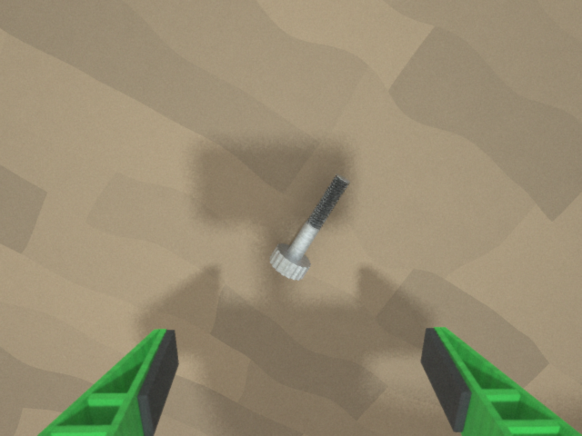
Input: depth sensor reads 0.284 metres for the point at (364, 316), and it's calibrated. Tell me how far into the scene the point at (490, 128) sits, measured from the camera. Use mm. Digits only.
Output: 237
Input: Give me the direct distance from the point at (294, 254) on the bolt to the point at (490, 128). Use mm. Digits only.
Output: 144
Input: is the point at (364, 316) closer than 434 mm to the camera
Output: yes
